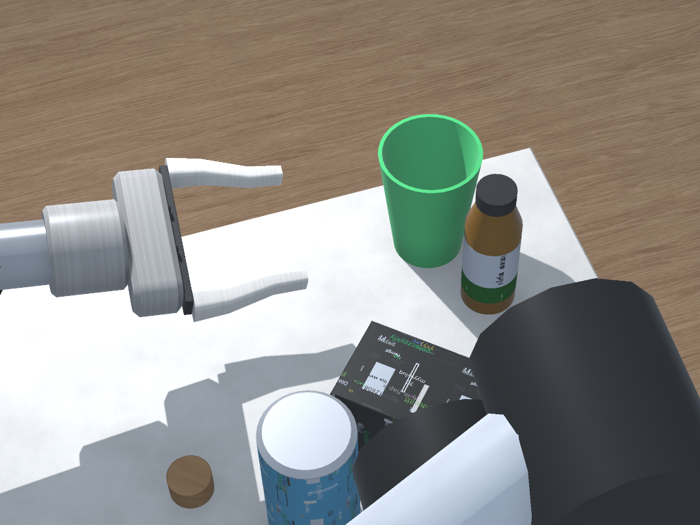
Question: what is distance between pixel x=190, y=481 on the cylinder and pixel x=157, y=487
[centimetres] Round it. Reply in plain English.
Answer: Measured in 3D, the distance from pixel x=190, y=481 on the cylinder to pixel x=157, y=487 is 4 centimetres.

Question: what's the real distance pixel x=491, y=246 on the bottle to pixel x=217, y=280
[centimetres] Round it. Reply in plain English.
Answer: Pixel x=491, y=246 on the bottle and pixel x=217, y=280 are 23 centimetres apart.

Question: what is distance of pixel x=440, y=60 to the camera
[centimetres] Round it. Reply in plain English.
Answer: Along the camera's viewing axis, pixel x=440, y=60 is 243 centimetres out.

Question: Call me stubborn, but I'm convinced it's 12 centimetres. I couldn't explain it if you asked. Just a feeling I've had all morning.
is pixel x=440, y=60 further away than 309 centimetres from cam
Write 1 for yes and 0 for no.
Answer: 0

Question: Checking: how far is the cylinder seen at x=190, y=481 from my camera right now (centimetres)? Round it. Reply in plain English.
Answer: The range from the camera to the cylinder seen at x=190, y=481 is 103 centimetres.

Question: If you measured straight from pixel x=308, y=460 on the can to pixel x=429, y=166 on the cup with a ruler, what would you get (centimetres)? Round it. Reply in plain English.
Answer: Going straight from pixel x=308, y=460 on the can to pixel x=429, y=166 on the cup covers 32 centimetres.

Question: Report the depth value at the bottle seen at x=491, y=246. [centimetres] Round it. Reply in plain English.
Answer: In camera coordinates, the bottle seen at x=491, y=246 has a depth of 107 centimetres.

